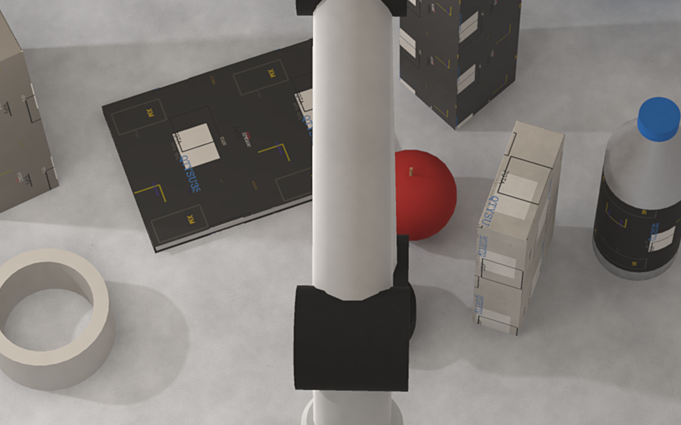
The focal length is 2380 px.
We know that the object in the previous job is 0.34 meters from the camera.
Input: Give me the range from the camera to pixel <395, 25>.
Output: I'd estimate 1.98 meters.
